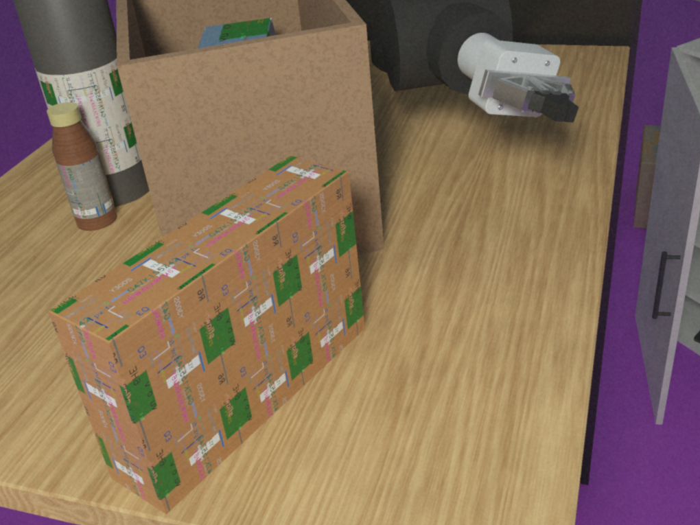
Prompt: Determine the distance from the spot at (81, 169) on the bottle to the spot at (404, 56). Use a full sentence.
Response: The Euclidean distance from the spot at (81, 169) on the bottle to the spot at (404, 56) measures 34.2 cm.

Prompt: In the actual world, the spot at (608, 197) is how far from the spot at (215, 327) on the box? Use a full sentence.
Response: Measured point to point, the spot at (215, 327) on the box and the spot at (608, 197) are 47 cm apart.

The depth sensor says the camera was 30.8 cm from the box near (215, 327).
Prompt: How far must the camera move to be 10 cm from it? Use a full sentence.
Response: It works out to 20.8 cm.

